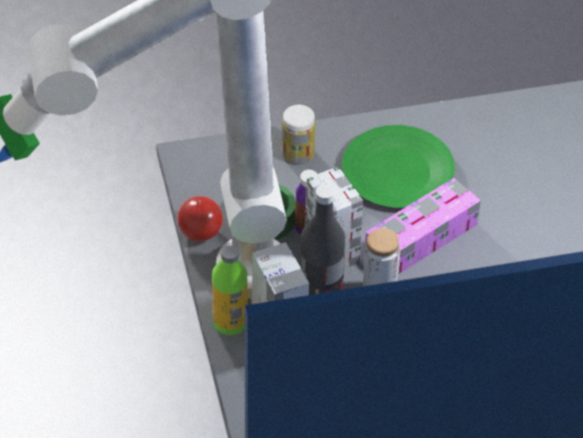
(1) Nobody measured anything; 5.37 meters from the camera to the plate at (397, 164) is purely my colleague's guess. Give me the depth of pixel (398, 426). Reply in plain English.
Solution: Along the camera's viewing axis, pixel (398, 426) is 3.73 meters out.
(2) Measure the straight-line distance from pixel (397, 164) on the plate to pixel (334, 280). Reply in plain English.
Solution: The vector from pixel (397, 164) on the plate to pixel (334, 280) has a length of 0.41 meters.
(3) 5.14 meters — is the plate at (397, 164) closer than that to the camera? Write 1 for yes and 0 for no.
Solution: 1
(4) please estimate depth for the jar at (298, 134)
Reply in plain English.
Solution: The depth of the jar at (298, 134) is 4.34 meters.
